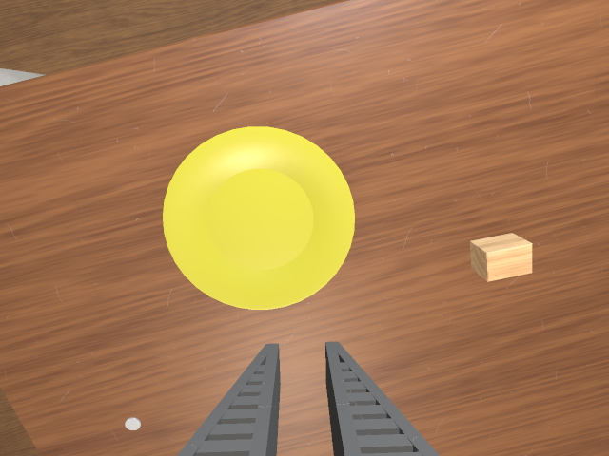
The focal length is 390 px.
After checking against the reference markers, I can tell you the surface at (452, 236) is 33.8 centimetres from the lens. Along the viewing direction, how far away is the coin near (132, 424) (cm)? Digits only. 36.7
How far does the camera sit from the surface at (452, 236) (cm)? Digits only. 33.8
